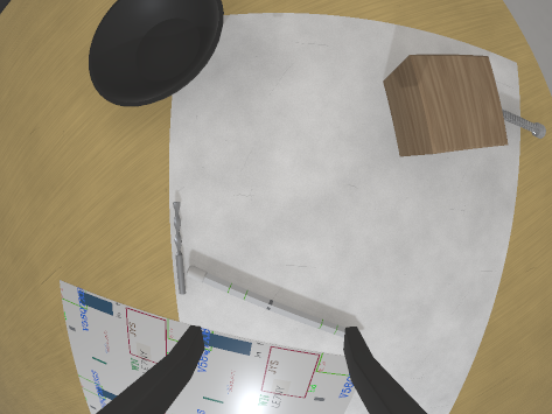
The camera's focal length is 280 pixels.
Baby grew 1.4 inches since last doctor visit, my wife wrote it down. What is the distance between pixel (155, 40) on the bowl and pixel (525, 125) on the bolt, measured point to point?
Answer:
Roughly 11.4 inches
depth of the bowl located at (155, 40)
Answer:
Roughly 6.9 inches
